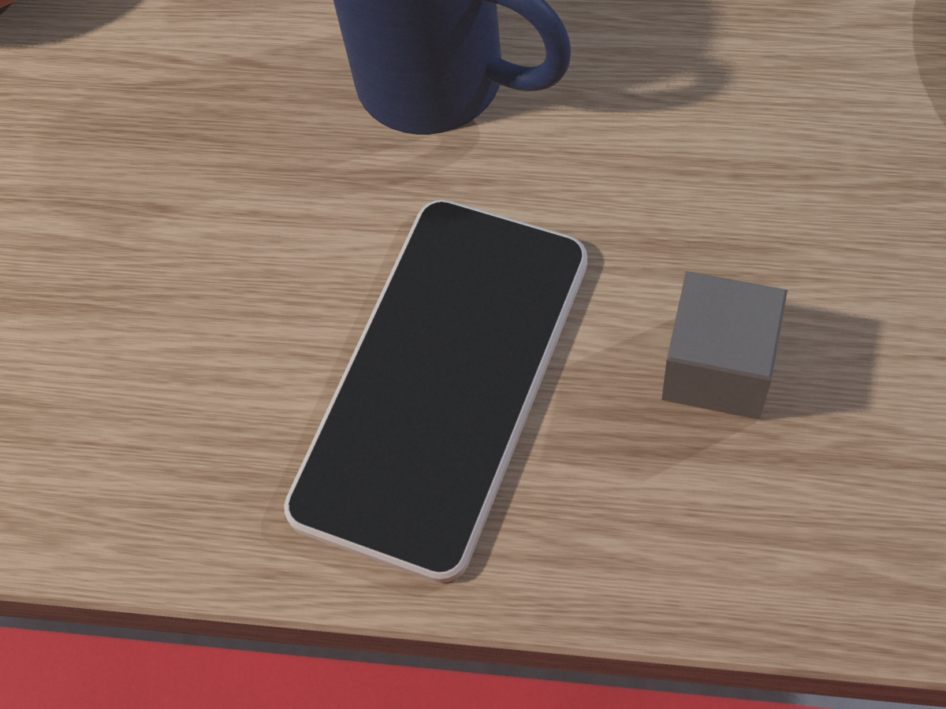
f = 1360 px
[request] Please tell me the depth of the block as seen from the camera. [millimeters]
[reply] 489
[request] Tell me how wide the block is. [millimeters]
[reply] 37
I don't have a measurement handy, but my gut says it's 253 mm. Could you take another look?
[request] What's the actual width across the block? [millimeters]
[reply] 37
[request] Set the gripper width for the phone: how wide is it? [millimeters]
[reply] 72
